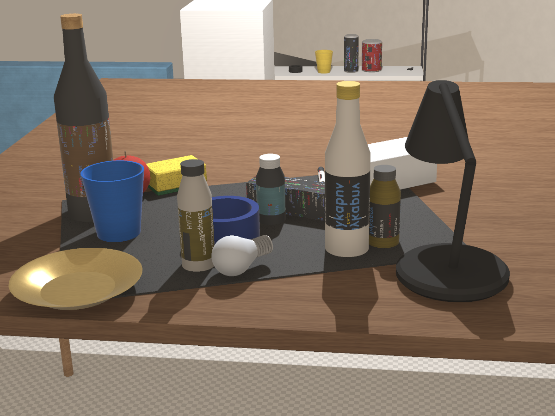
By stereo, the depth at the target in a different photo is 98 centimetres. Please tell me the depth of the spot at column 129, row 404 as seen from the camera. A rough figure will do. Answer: Close to 238 centimetres.
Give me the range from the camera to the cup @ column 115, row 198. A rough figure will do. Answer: Roughly 119 centimetres from the viewpoint.
